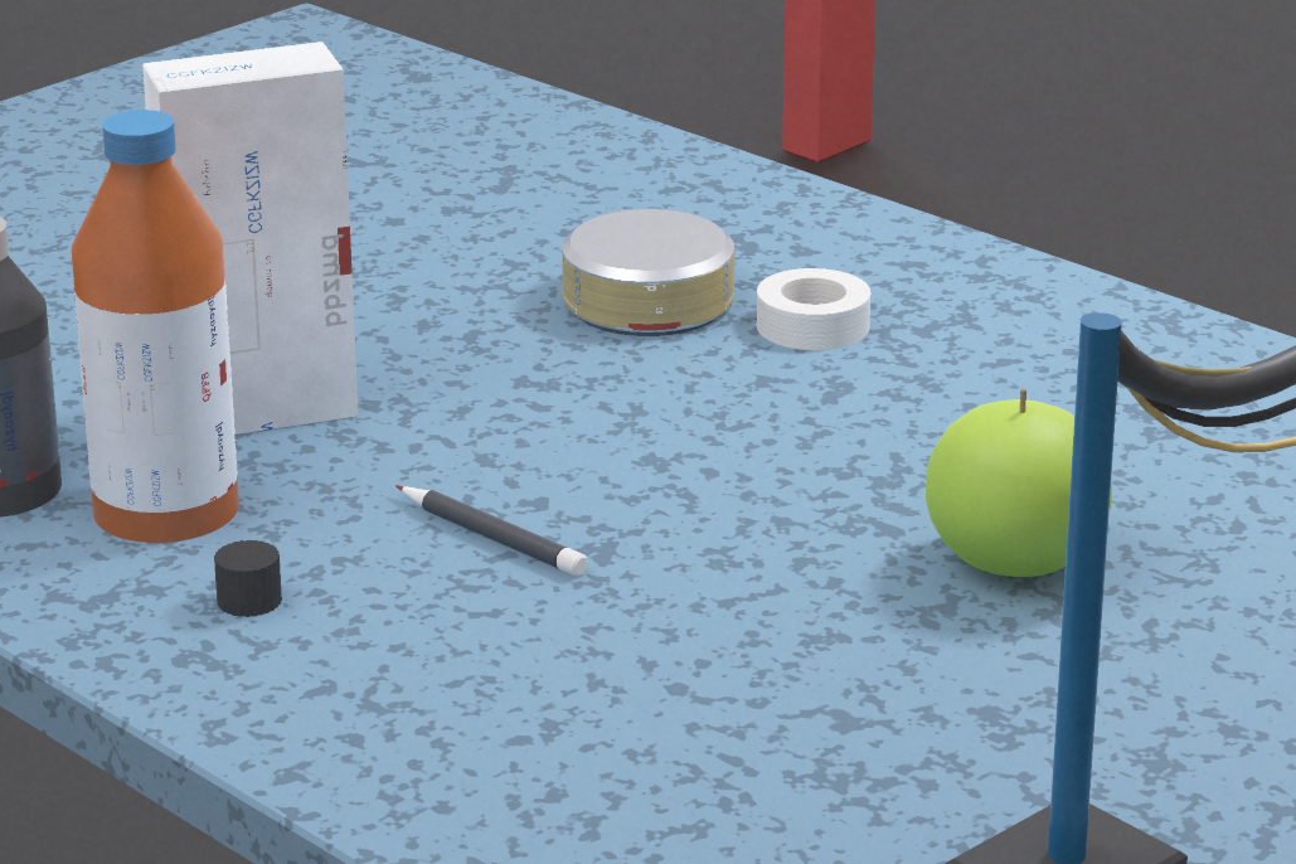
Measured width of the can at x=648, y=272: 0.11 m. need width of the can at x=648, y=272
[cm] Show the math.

Physical size ≈ 11.0 cm (given)
There's nothing to calculate: the width is 11.0 cm.
